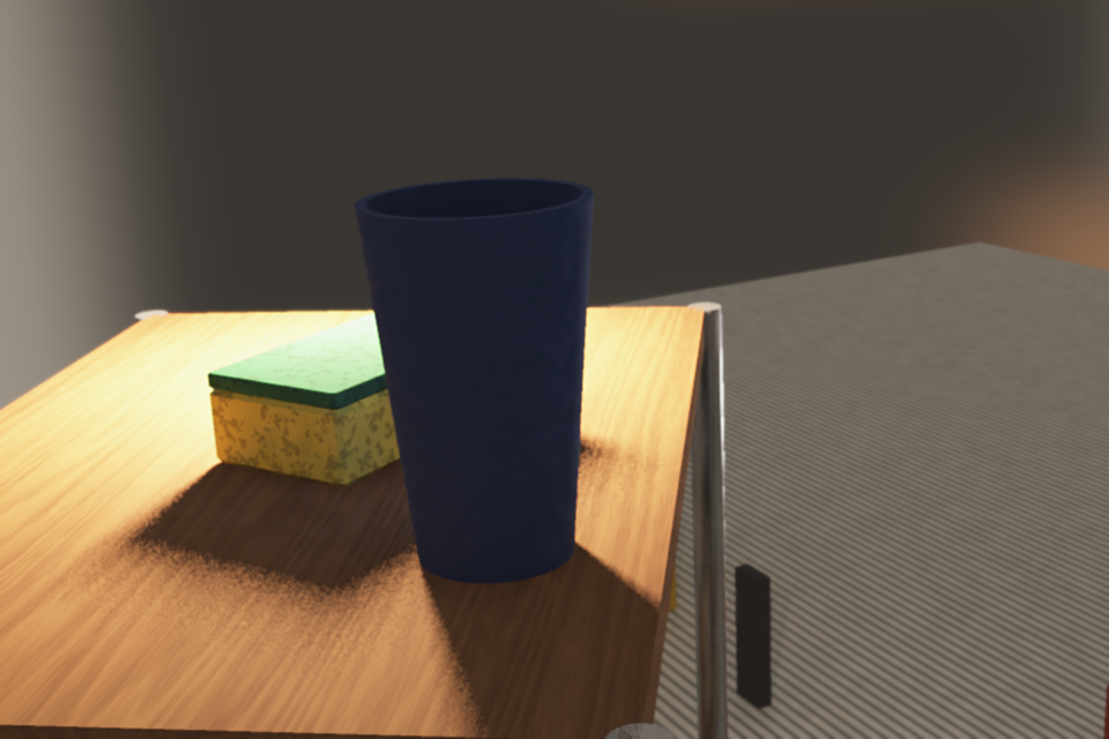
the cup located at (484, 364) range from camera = 0.395 m
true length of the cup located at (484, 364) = 0.119 m
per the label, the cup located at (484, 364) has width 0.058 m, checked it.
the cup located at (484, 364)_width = 0.058 m
